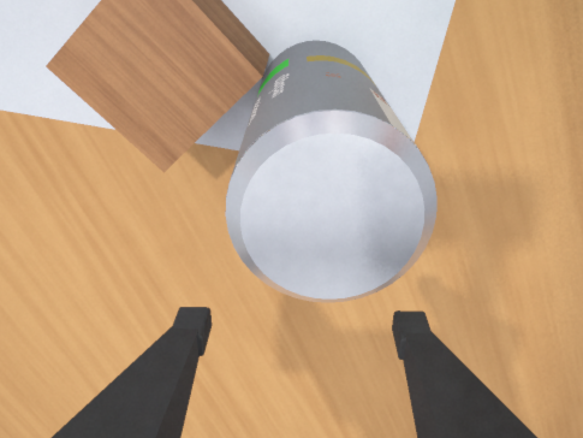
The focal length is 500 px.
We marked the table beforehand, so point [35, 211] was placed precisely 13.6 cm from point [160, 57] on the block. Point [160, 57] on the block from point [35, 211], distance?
13.6 cm.
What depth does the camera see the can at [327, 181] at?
11.7 cm.
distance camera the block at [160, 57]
18.2 cm.
